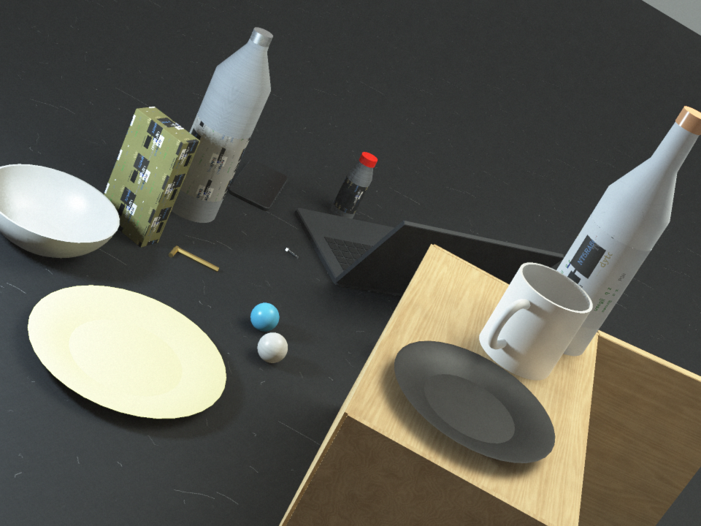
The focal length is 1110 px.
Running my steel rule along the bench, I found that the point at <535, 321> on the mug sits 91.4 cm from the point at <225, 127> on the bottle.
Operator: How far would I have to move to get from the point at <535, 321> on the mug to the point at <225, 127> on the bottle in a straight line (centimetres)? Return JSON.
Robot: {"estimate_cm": 91.4}
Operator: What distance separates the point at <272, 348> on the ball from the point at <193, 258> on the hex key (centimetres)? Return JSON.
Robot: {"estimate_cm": 31.6}
